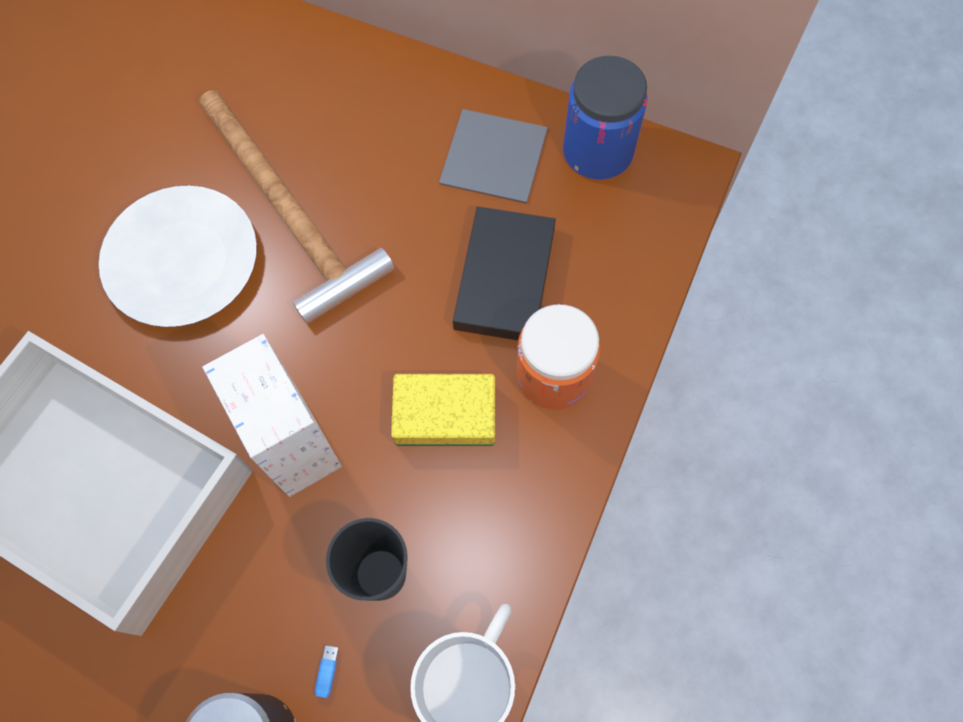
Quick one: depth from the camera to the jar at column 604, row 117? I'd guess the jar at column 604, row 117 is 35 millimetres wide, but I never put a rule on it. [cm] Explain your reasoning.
True size ≈ 7.6 cm
Opposite edges: (567, 111), (641, 123)
Size in pixels = √((641 − 567)² + (123 − 111)²) = 75 px
Focal length ≈ 920 px
Distance = focal length × true size / size in pixels = 920 × 7.6 / 75 = 93.2 cm
